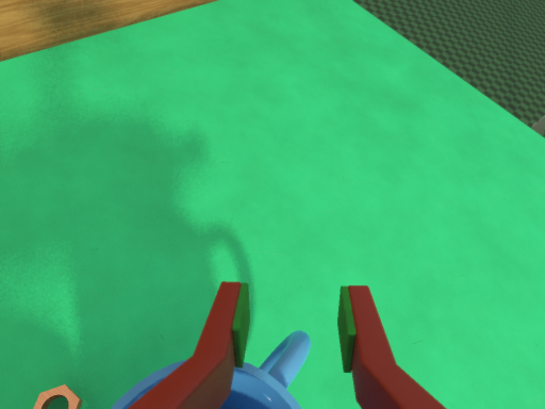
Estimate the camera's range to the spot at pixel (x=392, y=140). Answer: 38 centimetres
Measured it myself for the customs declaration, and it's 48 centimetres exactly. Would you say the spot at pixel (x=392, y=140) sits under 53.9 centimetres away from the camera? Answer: Yes
